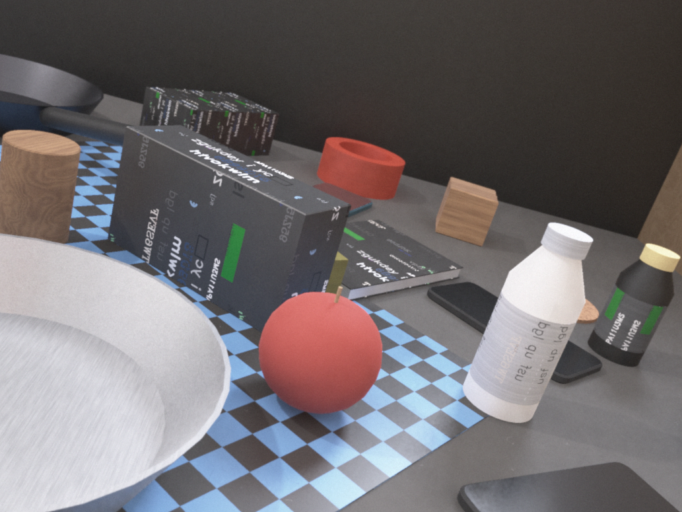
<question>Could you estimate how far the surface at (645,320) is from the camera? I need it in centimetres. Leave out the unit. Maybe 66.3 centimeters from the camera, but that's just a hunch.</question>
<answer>61.2</answer>
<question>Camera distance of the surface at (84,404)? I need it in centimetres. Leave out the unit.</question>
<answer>36.3</answer>
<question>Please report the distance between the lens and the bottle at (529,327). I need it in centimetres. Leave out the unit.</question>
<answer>45.4</answer>
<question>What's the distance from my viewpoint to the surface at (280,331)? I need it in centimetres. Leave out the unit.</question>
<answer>39.6</answer>
